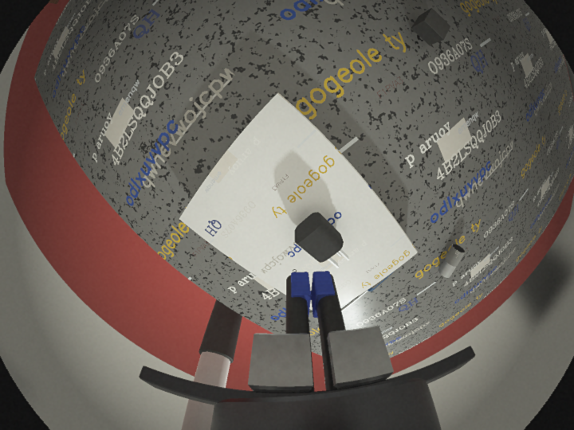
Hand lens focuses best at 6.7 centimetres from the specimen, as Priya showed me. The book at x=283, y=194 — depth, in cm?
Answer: 17.1 centimetres
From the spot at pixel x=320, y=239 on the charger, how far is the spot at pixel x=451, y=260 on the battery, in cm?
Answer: 23.9 centimetres
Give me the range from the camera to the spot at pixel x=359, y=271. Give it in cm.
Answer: 21 centimetres
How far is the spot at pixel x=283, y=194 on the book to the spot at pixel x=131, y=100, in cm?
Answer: 21.5 centimetres
